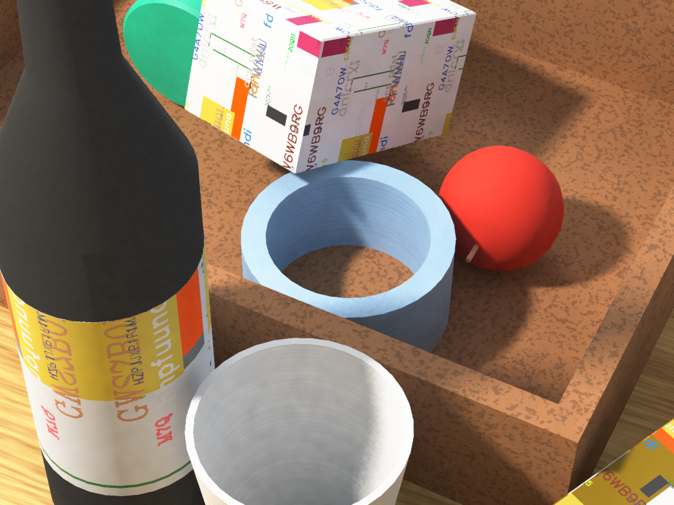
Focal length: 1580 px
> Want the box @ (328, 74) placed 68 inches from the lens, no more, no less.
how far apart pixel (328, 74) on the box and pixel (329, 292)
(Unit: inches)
4.3
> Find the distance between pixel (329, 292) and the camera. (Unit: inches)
30.2
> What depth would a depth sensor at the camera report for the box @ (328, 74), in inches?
28.4
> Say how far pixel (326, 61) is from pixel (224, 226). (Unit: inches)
4.7
